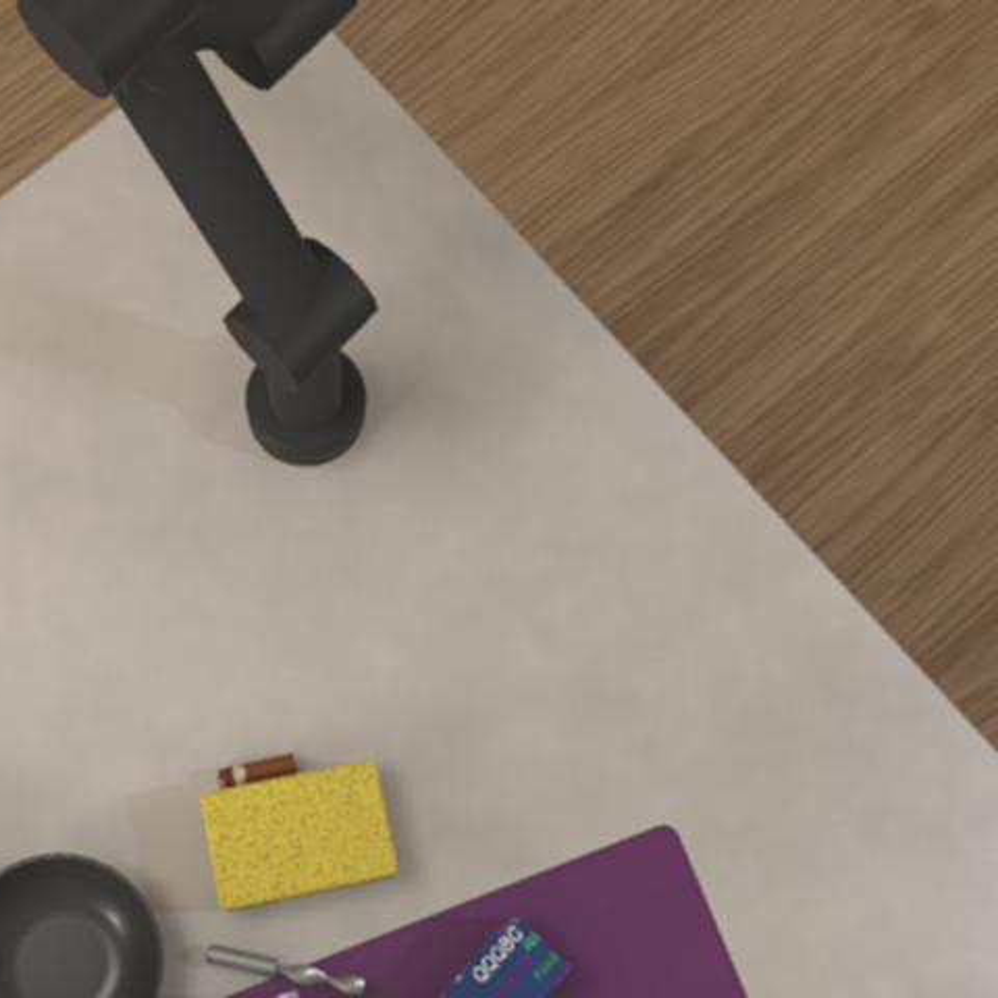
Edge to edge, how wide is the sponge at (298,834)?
2.9 inches
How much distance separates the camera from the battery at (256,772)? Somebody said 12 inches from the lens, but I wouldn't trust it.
47.2 inches
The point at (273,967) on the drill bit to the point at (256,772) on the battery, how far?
4.8 inches
